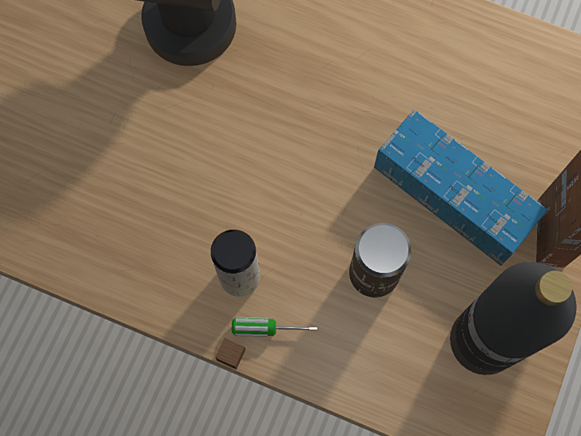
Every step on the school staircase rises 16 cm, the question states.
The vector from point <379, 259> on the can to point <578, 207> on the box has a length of 23.1 cm.
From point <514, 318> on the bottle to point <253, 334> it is 35.9 cm.
